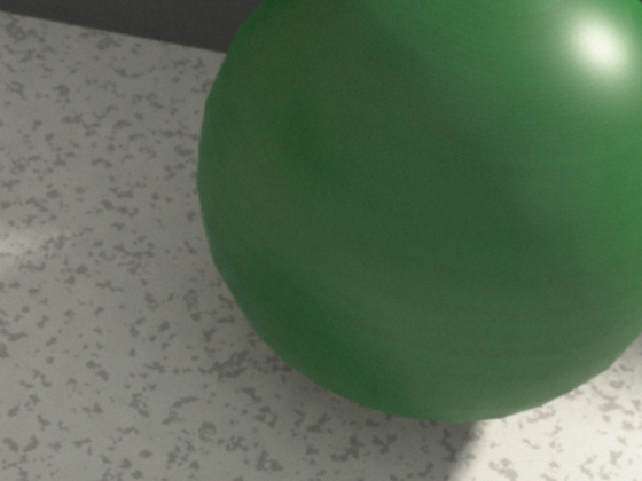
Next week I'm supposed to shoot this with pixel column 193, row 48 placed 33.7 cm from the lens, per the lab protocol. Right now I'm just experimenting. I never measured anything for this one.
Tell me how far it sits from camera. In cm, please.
28.5 cm
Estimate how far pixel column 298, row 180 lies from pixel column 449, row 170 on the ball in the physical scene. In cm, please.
1.8 cm
